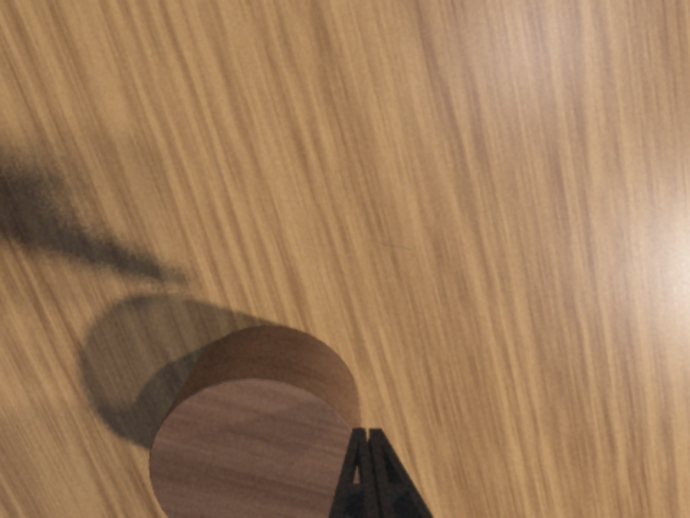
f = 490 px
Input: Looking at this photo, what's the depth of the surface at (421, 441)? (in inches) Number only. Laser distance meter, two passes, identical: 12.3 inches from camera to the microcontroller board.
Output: 6.2
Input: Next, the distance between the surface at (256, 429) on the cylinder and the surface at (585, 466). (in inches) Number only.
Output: 4.3
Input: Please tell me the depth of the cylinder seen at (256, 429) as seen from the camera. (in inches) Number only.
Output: 4.7
